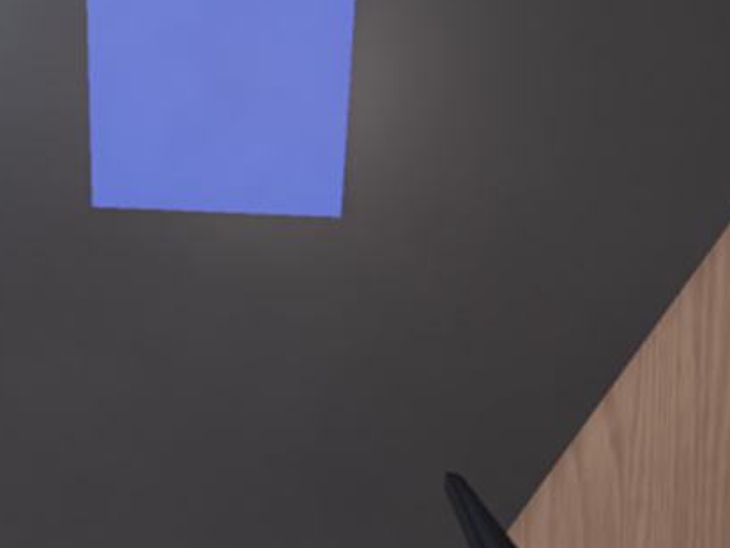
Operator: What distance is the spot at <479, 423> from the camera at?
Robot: Approximately 23.7 cm.
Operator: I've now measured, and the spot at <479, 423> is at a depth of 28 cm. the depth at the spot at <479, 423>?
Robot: 28 cm.
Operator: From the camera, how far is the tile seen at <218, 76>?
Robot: Approximately 21.6 cm.
